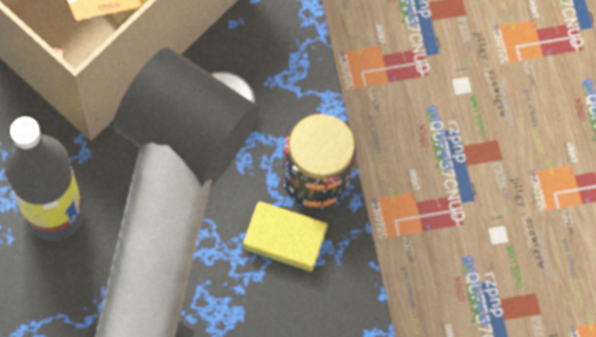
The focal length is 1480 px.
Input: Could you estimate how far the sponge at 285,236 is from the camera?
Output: approximately 1.86m
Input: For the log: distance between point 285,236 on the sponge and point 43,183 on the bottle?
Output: approximately 0.34m
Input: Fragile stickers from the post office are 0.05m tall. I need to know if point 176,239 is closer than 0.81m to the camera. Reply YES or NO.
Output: NO
